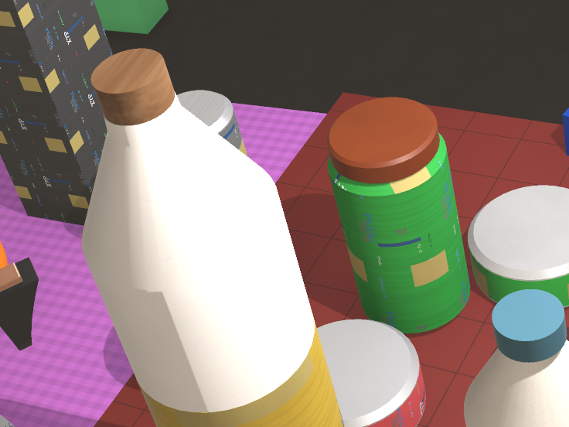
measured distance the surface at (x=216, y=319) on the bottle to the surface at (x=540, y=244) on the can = 30.6 centimetres
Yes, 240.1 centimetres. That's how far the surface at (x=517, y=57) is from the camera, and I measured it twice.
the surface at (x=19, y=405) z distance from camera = 85.6 centimetres
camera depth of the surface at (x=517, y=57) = 240.1 centimetres
